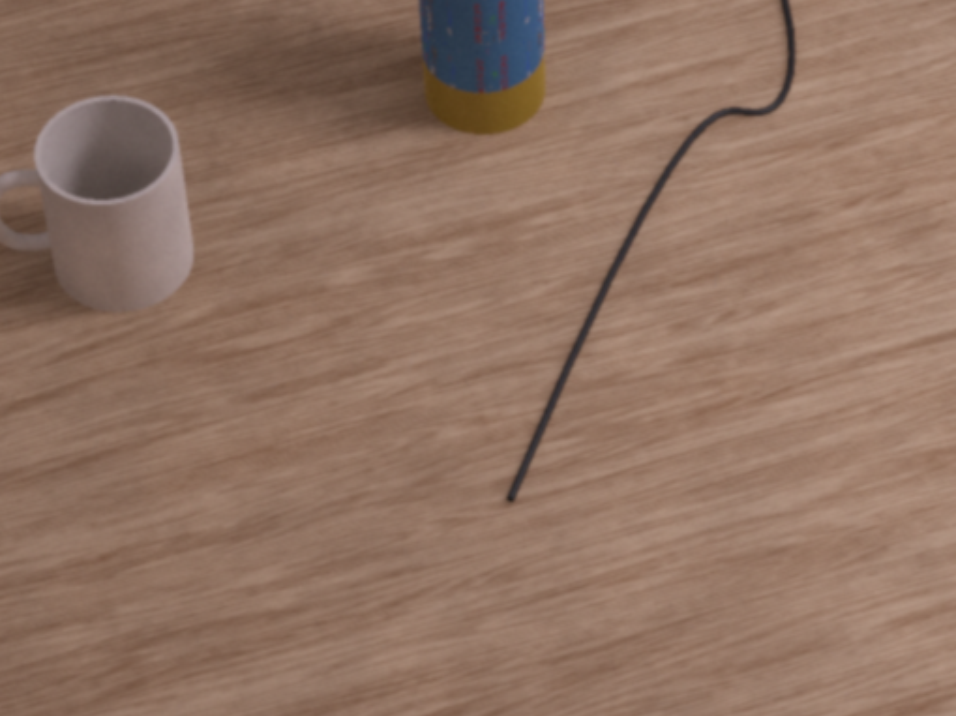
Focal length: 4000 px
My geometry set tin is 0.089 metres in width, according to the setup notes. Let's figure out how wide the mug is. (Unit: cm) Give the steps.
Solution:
Depth: about 237.7 cm
Endpoints: (38, 138), (185, 276)
Span in pixels = sqrt((185 - 38)^2 + (276 - 138)^2) = 202 px
True span = depth * span in pixels / focal length = 237.7 * 202 / 4000 = 12.0 cm
